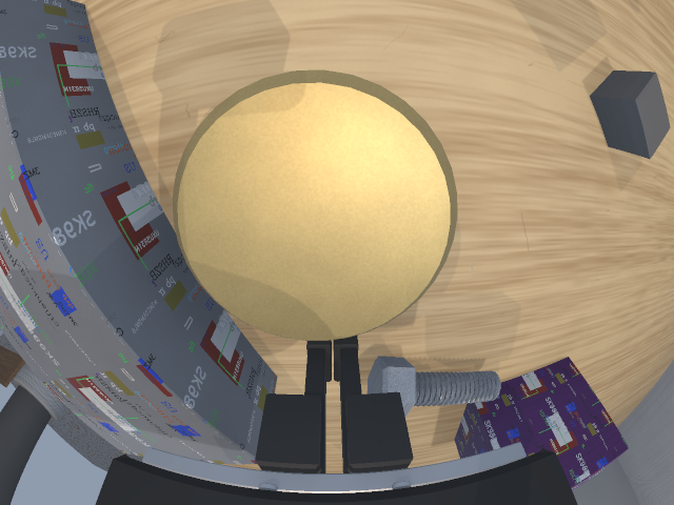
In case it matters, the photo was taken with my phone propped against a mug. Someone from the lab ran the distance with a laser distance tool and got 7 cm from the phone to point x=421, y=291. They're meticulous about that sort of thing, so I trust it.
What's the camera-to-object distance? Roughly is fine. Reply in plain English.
The camera is 7 cm from point x=421, y=291.
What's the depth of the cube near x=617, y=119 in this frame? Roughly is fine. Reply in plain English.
6 cm from the camera.
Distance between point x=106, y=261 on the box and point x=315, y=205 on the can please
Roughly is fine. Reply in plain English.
It comes to 6 cm.
